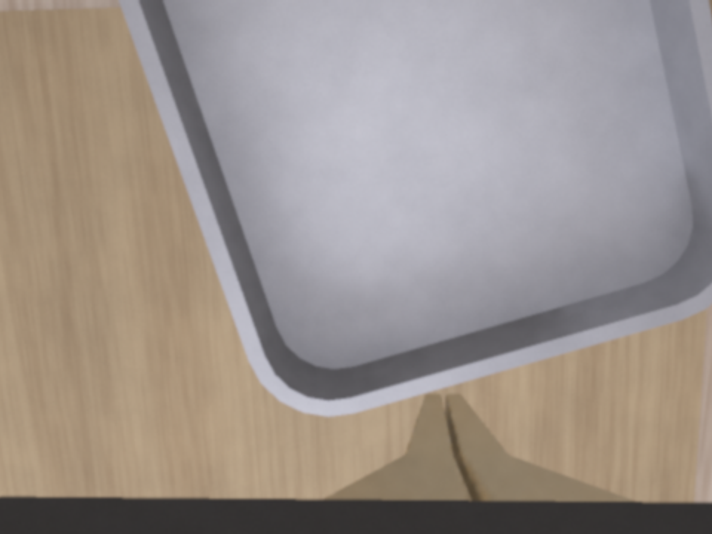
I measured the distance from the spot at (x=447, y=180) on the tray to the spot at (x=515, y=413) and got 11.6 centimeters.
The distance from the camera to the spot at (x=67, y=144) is 31.9 centimeters.
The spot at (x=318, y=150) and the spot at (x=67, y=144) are 10.8 centimeters apart.
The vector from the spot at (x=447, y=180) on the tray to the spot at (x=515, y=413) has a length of 11.6 centimeters.
